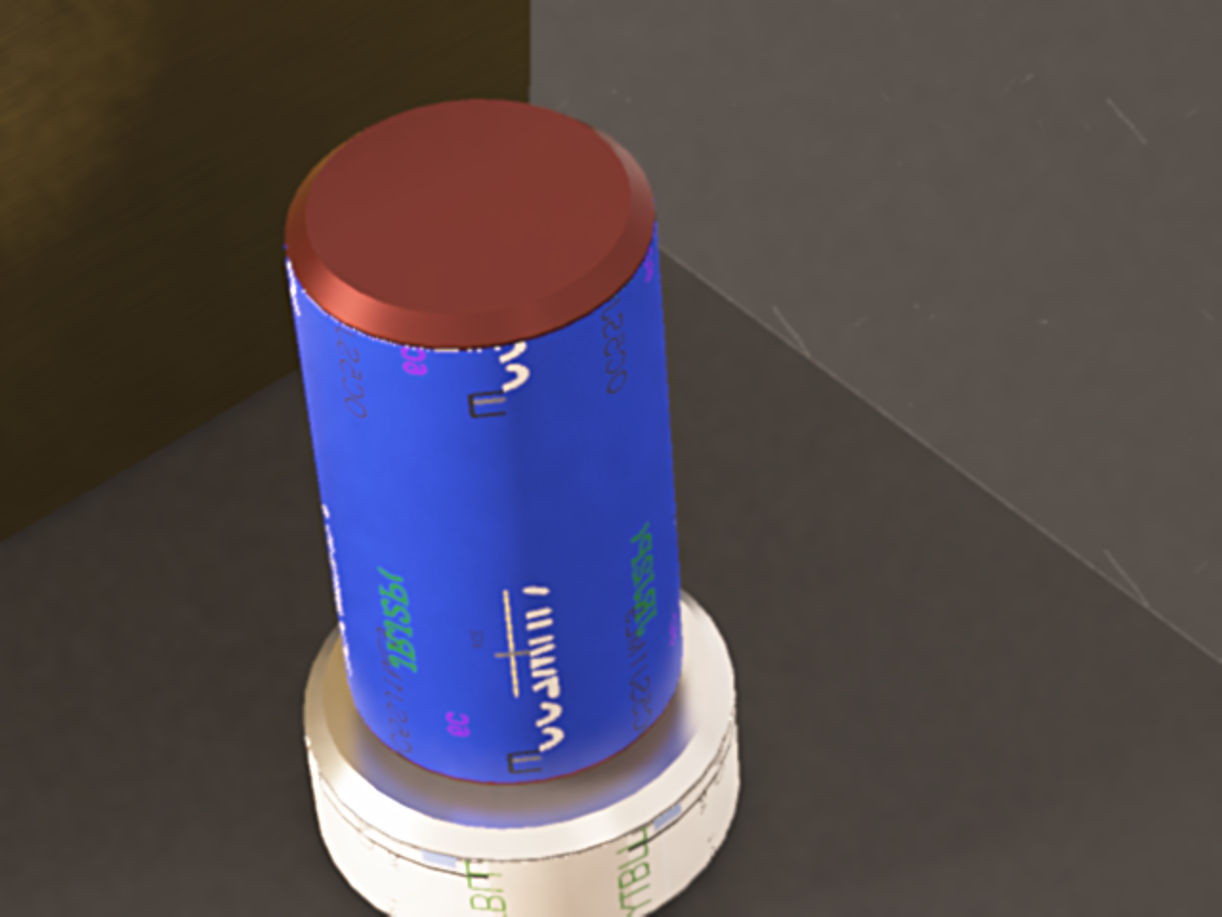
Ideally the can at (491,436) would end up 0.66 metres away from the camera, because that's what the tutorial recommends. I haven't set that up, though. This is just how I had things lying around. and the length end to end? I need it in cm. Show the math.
Depth ≈ 78.9 cm
Edge pixels: (459, 102), (521, 784)
Span in the image = sqrt((521 - 459)^2 + (784 - 102)^2) = 685 px
Focal length ≈ 4240 px
True span = depth * span in the image / focal length = 78.9 * 685 / 4240 = 12.7 cm
